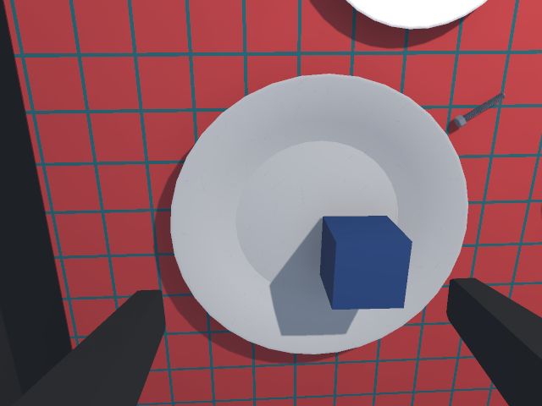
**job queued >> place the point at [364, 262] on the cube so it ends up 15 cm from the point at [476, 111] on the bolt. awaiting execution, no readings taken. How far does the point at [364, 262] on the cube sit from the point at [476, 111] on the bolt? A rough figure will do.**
Approx. 17 cm

